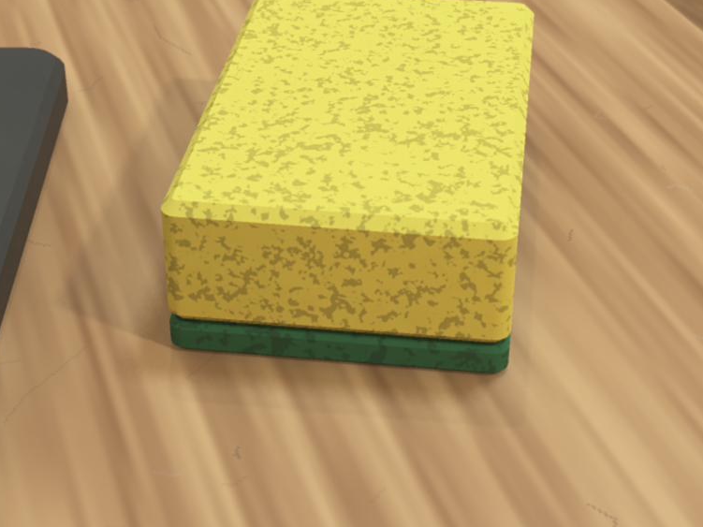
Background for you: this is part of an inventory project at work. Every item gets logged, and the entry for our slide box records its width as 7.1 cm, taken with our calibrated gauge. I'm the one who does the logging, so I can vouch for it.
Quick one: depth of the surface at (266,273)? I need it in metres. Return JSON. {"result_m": 0.261}
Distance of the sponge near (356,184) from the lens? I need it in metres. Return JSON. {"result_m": 0.262}
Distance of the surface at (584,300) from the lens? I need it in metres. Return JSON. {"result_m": 0.286}
